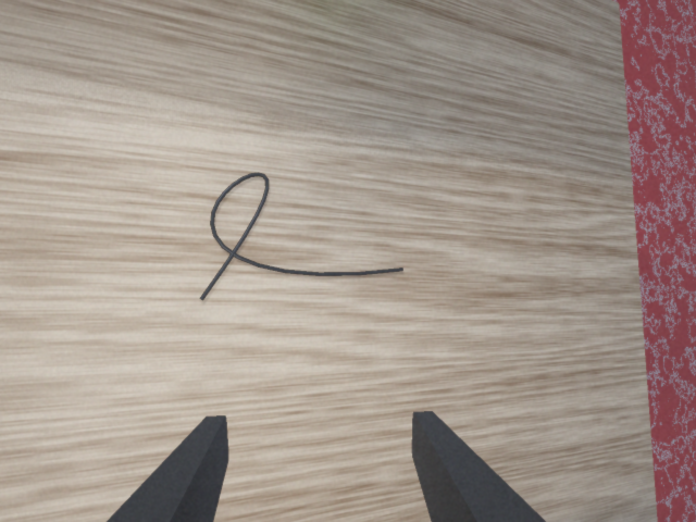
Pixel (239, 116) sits 0.395m from the camera.
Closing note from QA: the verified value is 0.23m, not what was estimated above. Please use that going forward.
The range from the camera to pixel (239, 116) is 0.23m.
